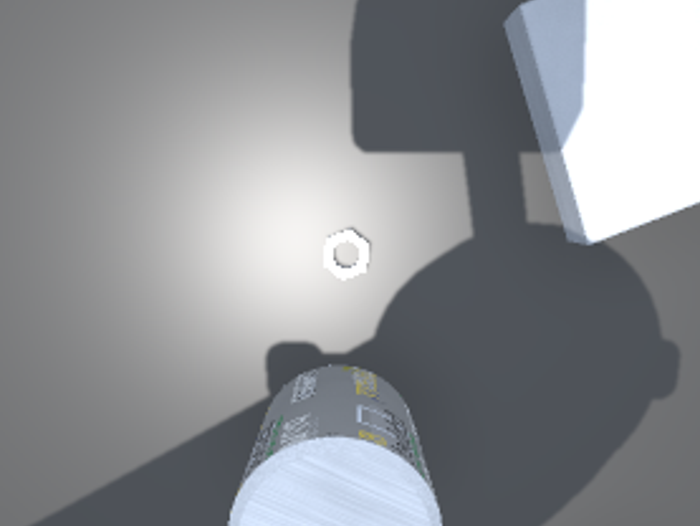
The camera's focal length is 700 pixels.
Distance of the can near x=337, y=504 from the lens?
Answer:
22.1 cm
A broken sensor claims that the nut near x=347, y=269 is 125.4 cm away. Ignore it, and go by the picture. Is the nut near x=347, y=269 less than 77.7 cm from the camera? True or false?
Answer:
true
